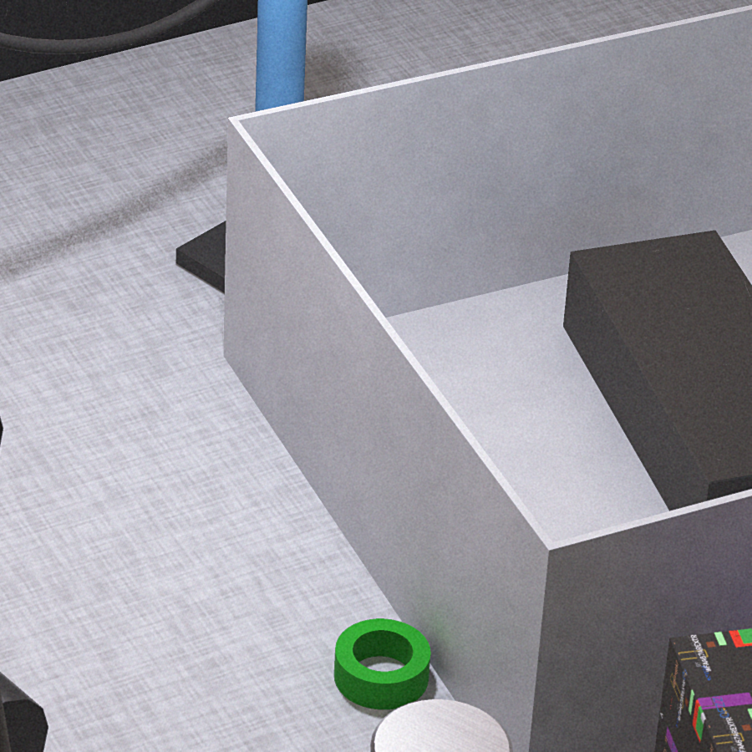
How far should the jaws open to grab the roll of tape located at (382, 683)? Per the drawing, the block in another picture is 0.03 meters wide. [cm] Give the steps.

Distance: about 173.2 cm
Edge pixels: (334, 661), (428, 666)
Span in the image = sqrt((428 - 334)^2 + (666 - 661)^2) = 94 px
Focal length: about 3300 px
Actual span = distance * span in the image / focal length = 173.2 * 94 / 3300 = 4.9 cm
